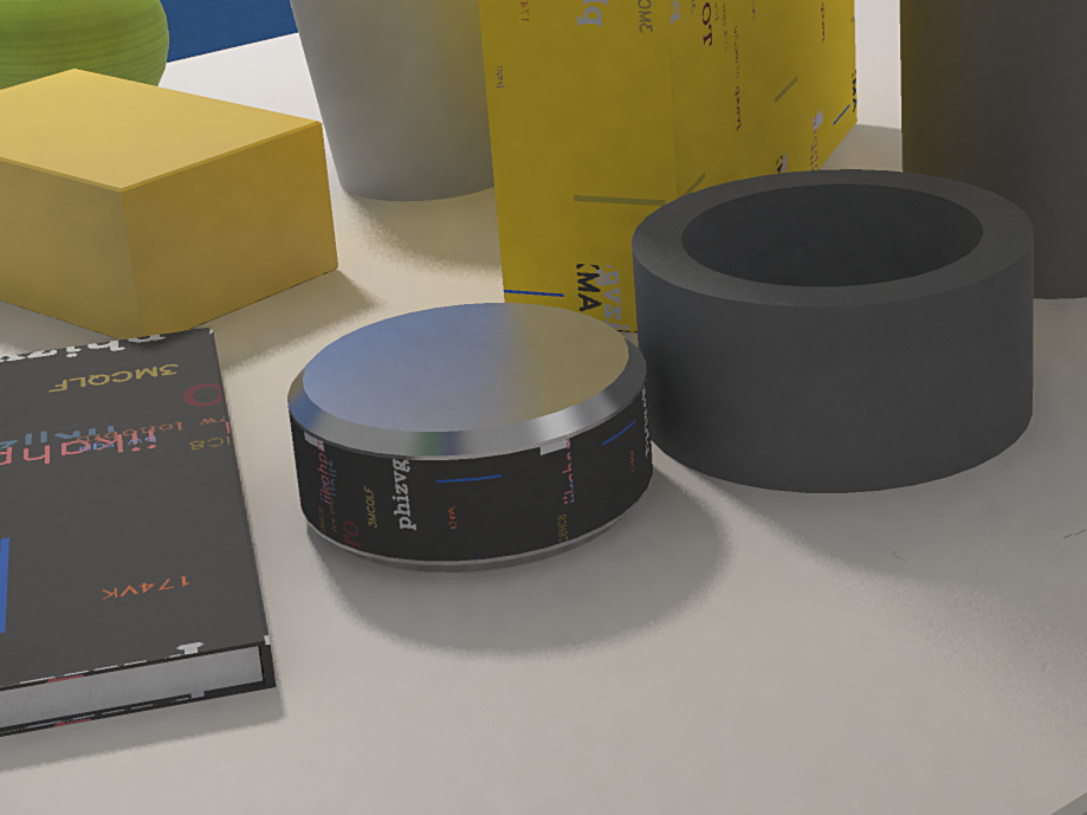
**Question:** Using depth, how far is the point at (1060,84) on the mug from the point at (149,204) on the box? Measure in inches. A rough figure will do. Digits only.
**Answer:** 10

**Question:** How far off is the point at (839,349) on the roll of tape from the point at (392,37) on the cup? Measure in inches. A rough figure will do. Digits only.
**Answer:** 10

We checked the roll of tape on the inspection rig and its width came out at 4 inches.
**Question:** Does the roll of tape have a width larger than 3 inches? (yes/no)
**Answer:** yes

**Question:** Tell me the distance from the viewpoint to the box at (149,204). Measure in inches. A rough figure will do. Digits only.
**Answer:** 26

